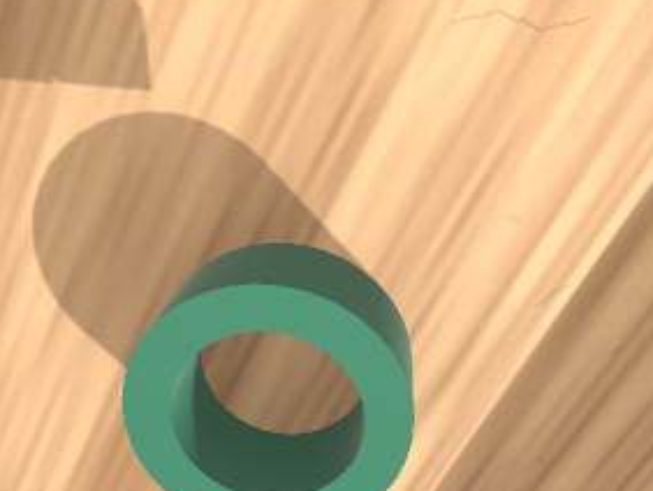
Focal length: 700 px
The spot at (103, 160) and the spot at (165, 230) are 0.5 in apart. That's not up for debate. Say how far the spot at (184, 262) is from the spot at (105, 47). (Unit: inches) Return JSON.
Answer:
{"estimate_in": 1.2}
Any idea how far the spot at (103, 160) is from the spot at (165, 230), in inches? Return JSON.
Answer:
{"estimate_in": 0.5}
